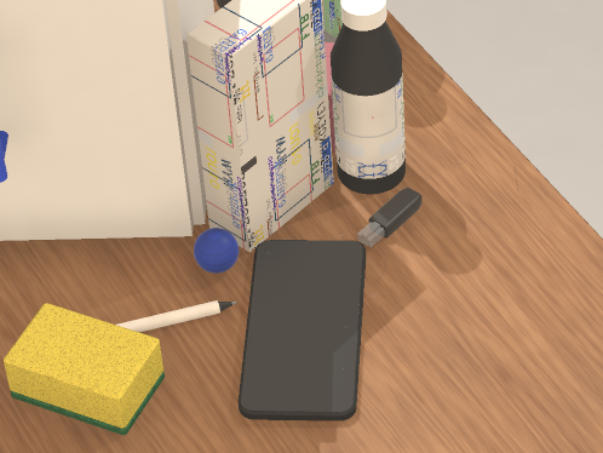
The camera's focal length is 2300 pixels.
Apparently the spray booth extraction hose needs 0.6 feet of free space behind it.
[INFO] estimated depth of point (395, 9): 10.3 feet
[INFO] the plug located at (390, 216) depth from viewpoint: 5.2 feet
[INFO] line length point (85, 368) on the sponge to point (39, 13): 0.7 feet
